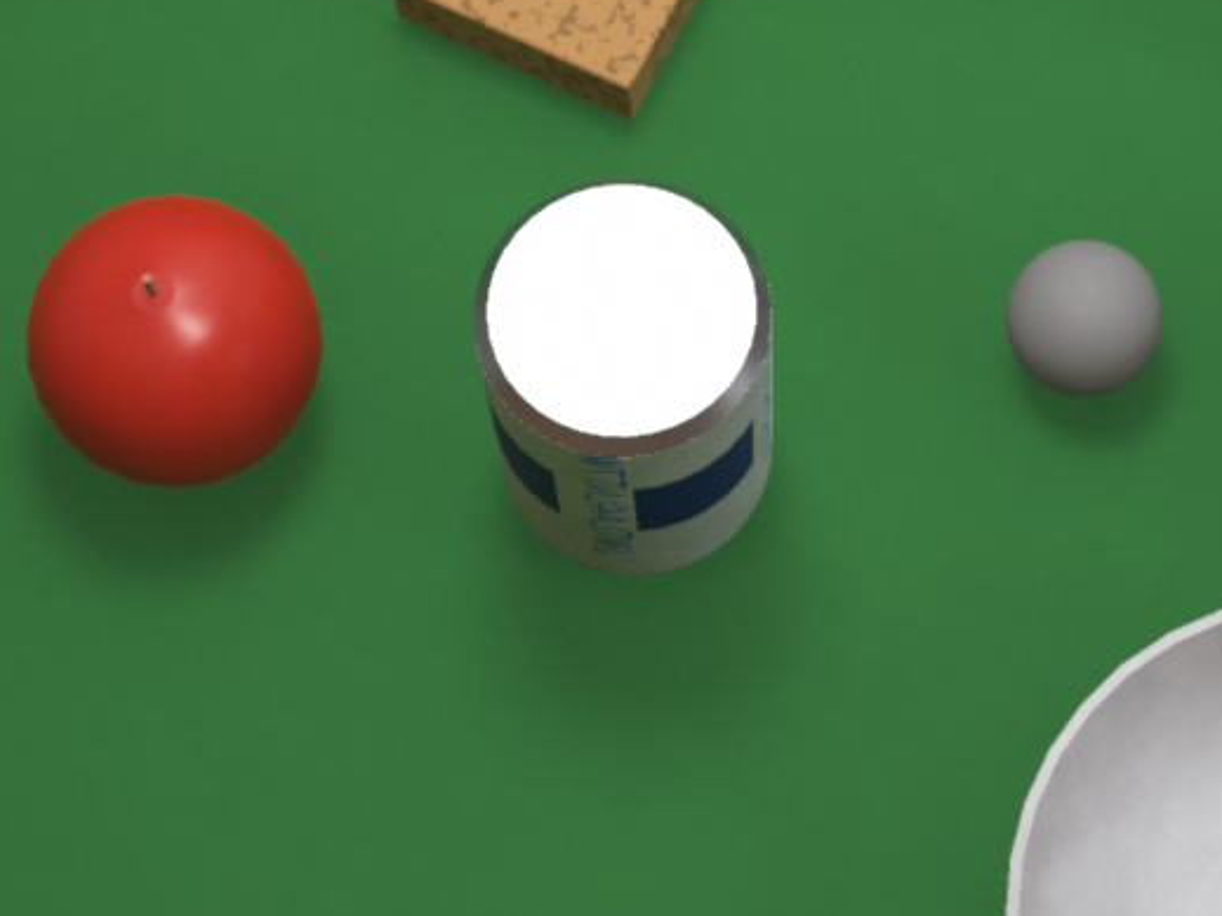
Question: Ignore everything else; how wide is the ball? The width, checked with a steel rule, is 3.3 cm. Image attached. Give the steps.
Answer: Physical span = 3.3 cm (as stated)
Answer: 3.3 cm
